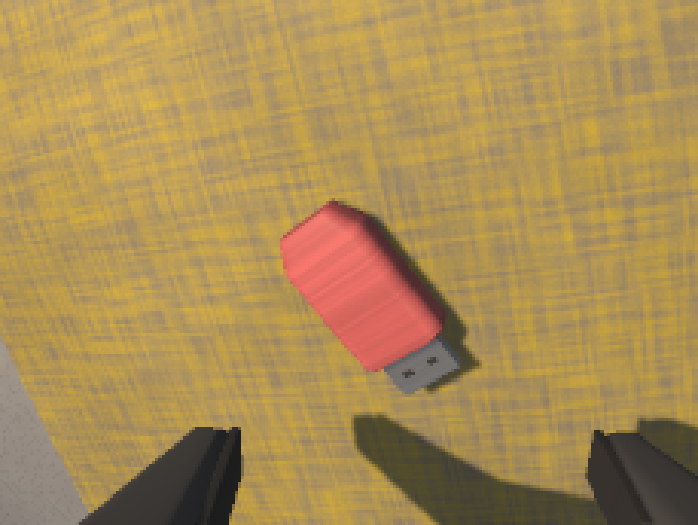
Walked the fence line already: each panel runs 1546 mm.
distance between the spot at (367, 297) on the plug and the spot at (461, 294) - 20 mm
